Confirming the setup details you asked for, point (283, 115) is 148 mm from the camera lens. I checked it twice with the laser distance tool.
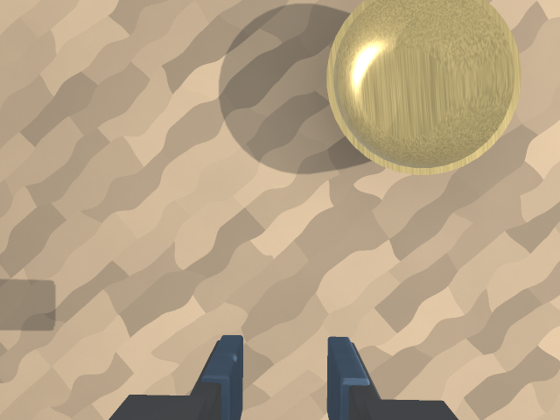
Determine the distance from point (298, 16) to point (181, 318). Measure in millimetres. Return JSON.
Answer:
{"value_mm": 146}
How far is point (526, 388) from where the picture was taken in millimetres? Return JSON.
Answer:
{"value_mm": 150}
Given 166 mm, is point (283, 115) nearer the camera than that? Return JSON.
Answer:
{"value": true}
